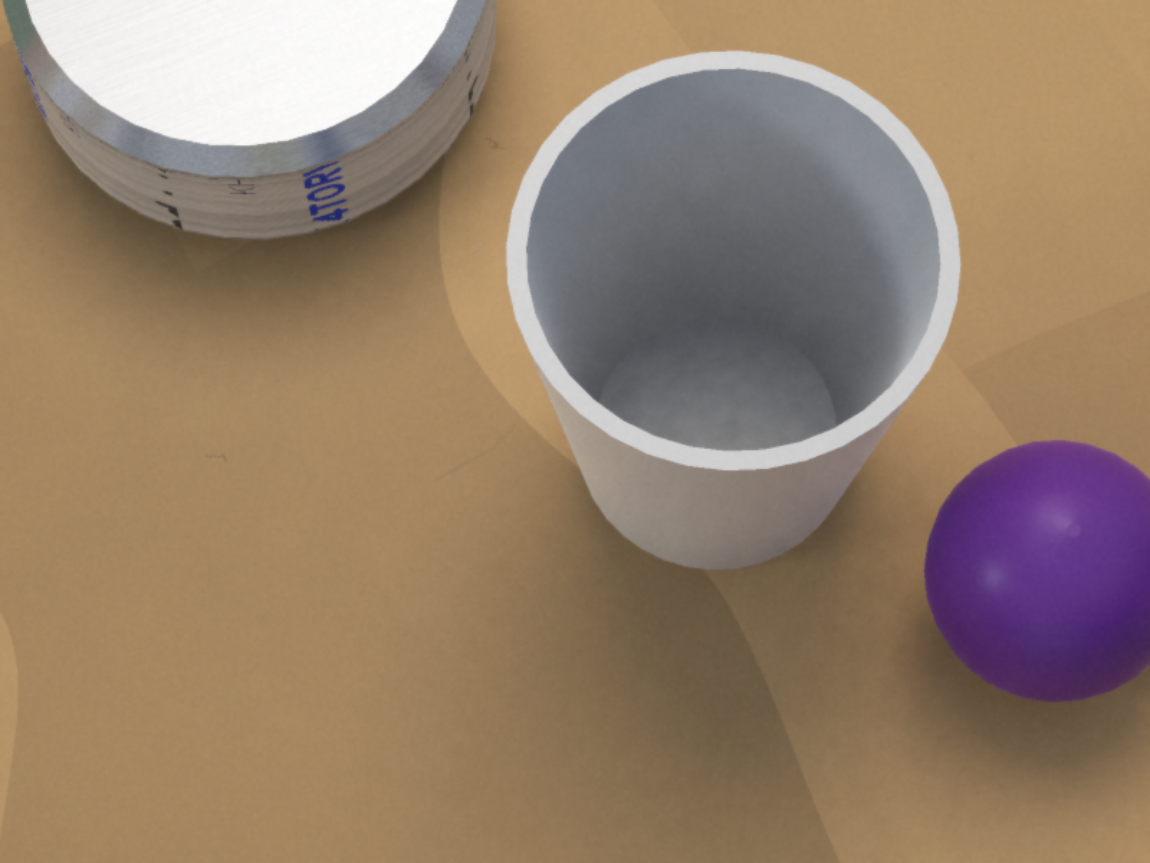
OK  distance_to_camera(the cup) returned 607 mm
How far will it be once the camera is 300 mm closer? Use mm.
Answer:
307
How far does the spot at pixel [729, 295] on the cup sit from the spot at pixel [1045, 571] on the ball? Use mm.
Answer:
87
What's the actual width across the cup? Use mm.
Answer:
72
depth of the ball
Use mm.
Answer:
556
